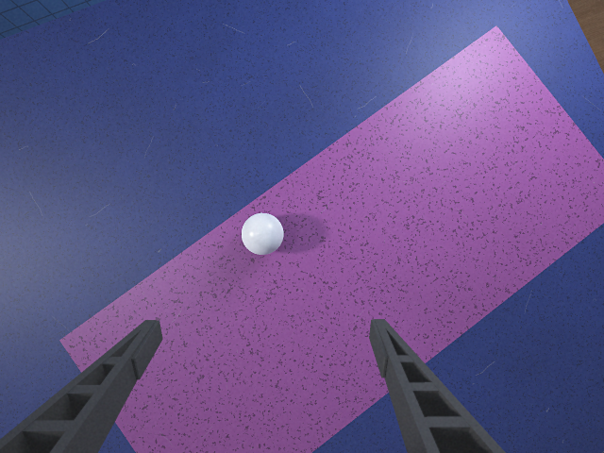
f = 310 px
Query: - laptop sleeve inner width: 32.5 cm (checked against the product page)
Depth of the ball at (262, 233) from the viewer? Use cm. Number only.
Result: 29.7
